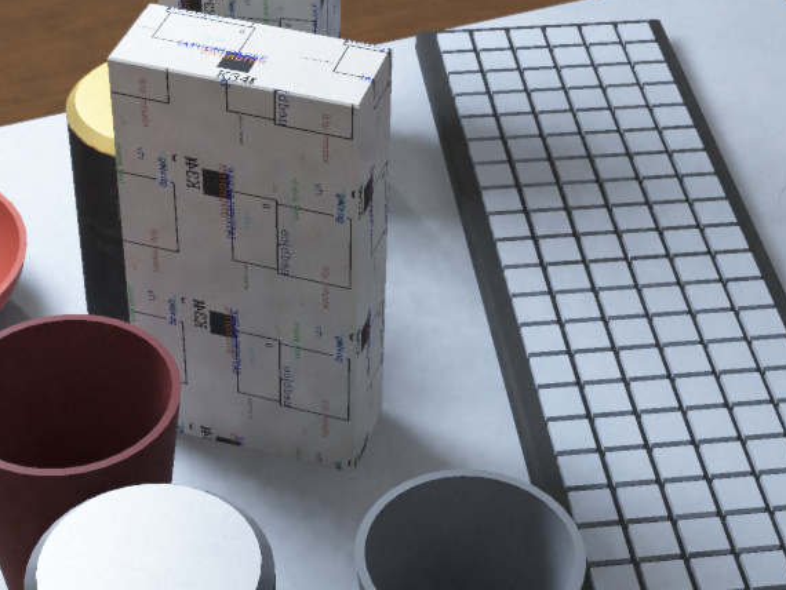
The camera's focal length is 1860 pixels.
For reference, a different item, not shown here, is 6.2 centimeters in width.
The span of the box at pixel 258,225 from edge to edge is 9.8 centimeters.
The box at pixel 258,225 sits 66.6 centimeters from the camera.
